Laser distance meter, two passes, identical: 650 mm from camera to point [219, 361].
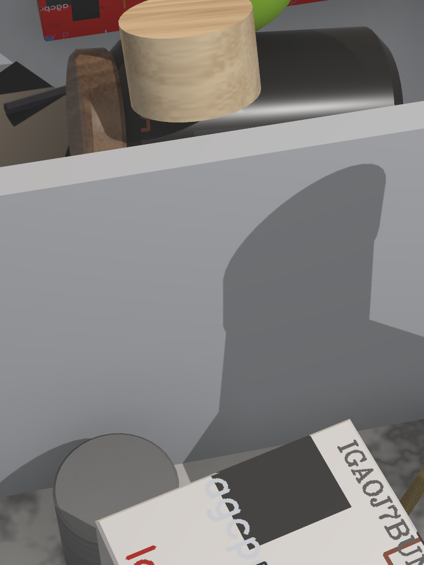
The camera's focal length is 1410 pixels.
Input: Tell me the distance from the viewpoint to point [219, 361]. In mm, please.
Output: 650 mm
